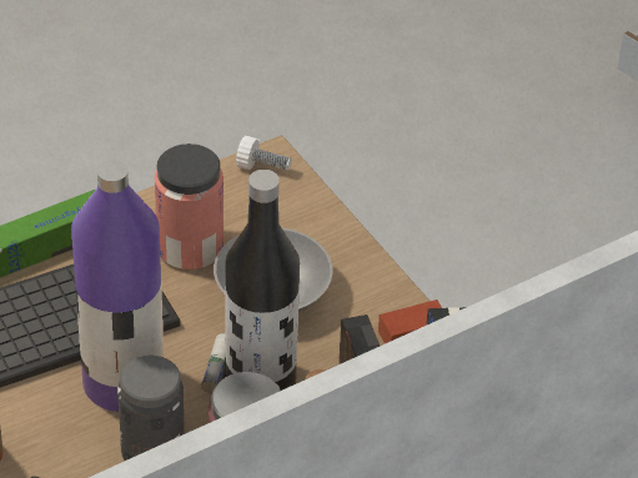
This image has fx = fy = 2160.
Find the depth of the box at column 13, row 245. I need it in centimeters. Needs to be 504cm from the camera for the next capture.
The camera is 241cm from the box at column 13, row 245.
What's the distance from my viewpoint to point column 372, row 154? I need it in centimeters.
Close to 370cm.
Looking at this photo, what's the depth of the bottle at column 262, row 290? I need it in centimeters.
Maybe 218cm.
